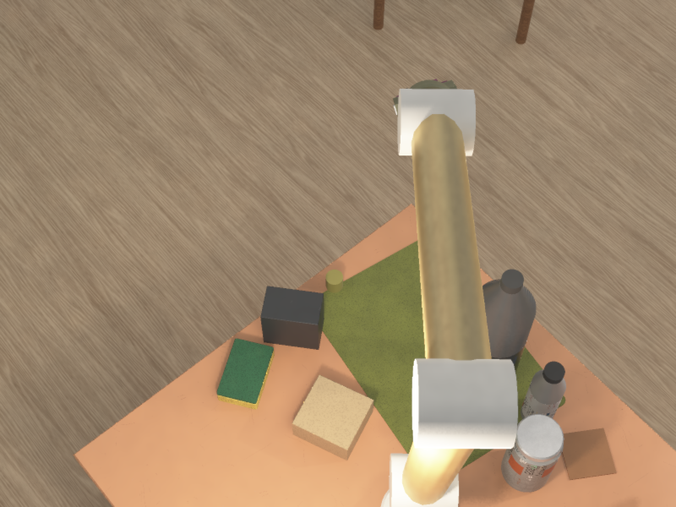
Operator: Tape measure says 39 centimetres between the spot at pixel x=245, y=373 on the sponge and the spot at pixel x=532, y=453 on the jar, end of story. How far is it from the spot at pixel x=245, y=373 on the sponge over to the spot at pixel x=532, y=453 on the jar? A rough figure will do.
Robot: 39 centimetres
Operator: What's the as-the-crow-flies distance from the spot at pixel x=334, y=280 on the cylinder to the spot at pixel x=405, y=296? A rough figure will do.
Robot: approx. 10 centimetres
